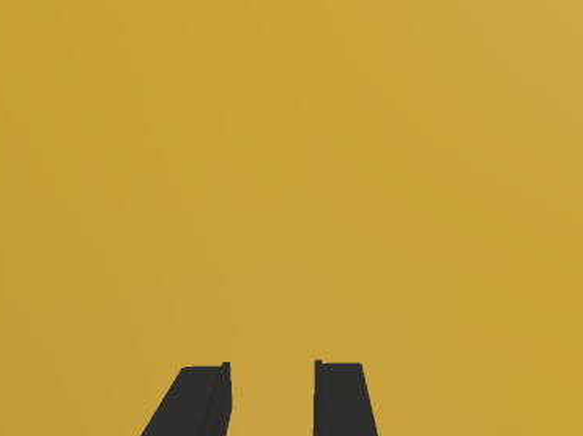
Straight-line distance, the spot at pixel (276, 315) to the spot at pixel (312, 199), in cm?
That's roughly 3.9 cm.
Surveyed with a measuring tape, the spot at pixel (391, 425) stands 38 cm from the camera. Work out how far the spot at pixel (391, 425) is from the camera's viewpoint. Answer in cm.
It's 38 cm away.
